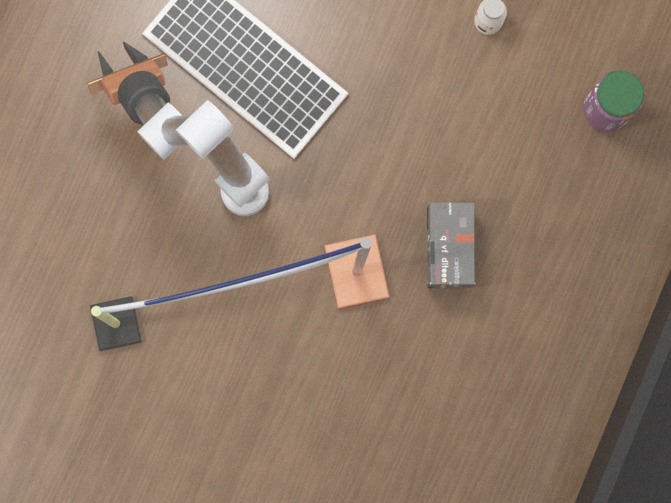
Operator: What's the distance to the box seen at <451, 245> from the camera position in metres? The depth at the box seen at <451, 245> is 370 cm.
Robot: The stated value is 3.7 m.
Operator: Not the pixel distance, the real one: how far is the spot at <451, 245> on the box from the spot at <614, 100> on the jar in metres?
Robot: I get 0.4 m.
